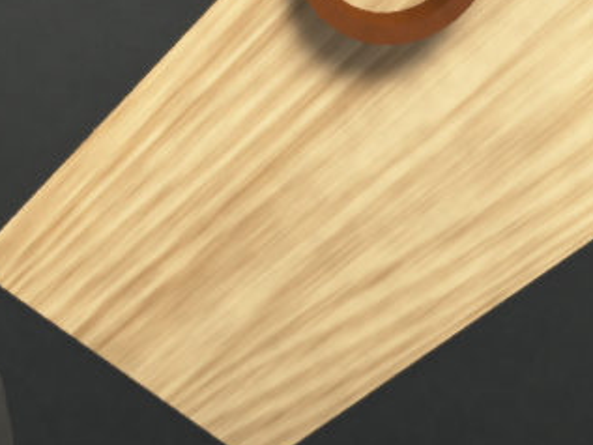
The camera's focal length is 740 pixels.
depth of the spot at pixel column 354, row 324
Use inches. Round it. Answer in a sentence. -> Its depth is about 20 inches.
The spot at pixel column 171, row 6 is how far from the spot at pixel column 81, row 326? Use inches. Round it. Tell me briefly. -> Looks like 9 inches.
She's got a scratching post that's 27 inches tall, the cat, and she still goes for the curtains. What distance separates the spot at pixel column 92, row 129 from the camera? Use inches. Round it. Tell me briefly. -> Roughly 17 inches from the viewpoint.
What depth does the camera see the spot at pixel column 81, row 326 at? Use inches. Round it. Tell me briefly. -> 20 inches.
